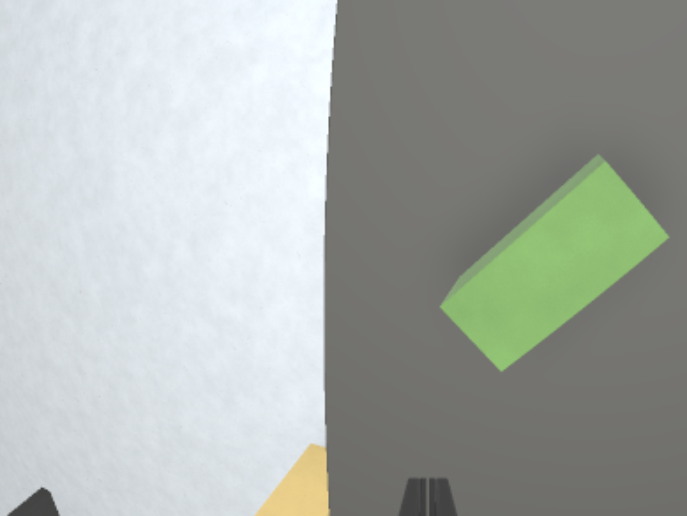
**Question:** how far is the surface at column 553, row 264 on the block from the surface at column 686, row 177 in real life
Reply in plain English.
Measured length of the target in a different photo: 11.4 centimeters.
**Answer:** The segment joining the surface at column 553, row 264 on the block and the surface at column 686, row 177 has a length of 11 centimeters.

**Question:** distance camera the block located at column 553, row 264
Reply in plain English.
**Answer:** Along the camera's viewing axis, the block located at column 553, row 264 is 26.1 centimeters out.

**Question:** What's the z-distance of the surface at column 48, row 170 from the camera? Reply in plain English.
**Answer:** The surface at column 48, row 170 sits 137.5 centimeters from the camera.

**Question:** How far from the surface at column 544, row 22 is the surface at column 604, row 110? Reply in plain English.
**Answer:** The surface at column 604, row 110 and the surface at column 544, row 22 are 6.5 centimeters apart.

